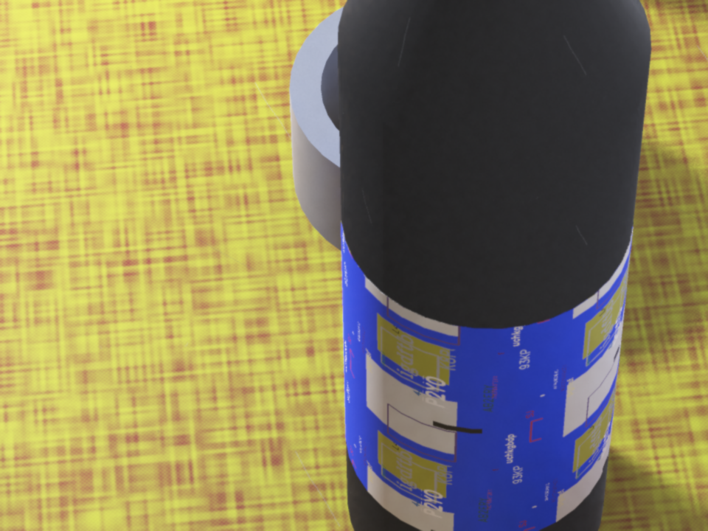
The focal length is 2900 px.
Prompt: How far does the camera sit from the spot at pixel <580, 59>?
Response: around 78.2 cm

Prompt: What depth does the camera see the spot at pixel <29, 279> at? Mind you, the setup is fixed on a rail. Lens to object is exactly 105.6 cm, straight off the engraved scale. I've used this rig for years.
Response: 105.6 cm

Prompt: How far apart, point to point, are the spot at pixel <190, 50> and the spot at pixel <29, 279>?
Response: around 12.4 cm

